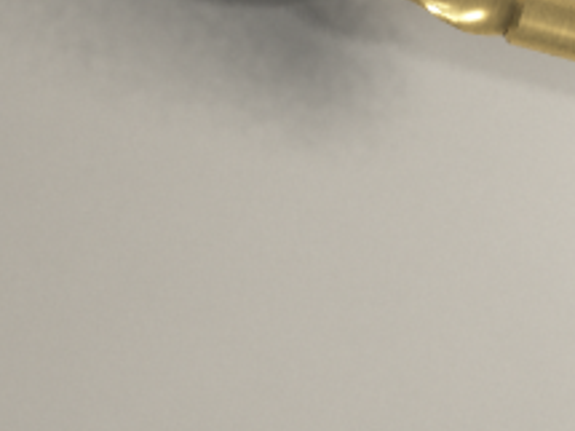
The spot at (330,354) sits 200 mm from the camera.
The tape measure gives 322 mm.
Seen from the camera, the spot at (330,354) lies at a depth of 322 mm.
